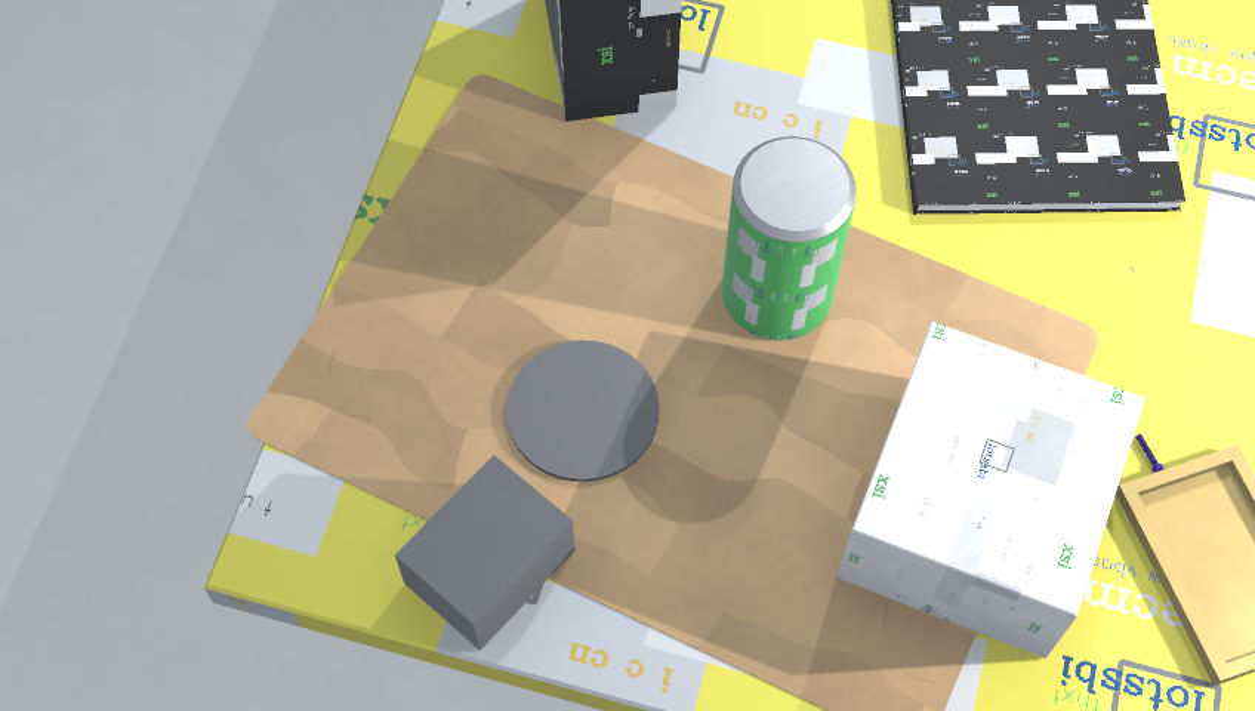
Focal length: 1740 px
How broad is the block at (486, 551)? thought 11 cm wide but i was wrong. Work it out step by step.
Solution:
Depth ≈ 92.5 cm
Edge pixels: (432, 608), (540, 494)
Span in pixels = √((540 − 432)² + (608 − 494)²) = 157 px
Actual span = depth × span in pixels ÷ focal length = 92.5 × 157 ÷ 1740 = 8.3 cm
